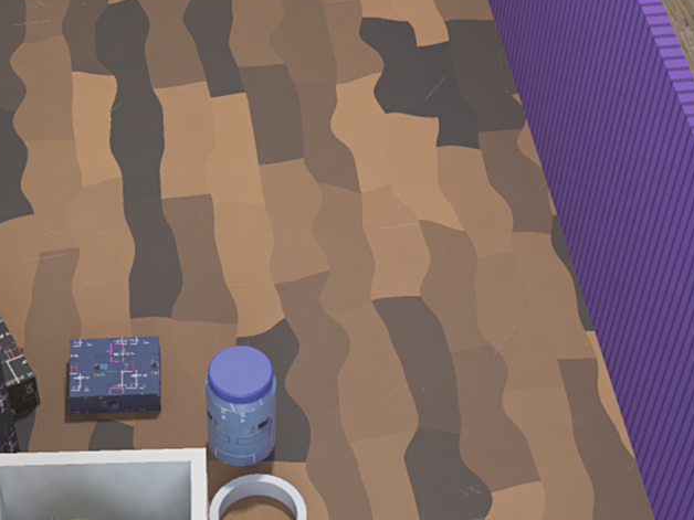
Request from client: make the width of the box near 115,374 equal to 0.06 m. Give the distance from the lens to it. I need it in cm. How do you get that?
Actual size ≈ 9.1 cm
Endpoints: (70, 376), (161, 373)
Apparent size = √((161 - 70)² + (376 - 373)²) = 91 px
Focal length ≈ 1590 px
Distance = focal length · actual size / apparent size = 1590 · 9.1 / 91 = 159.0 cm
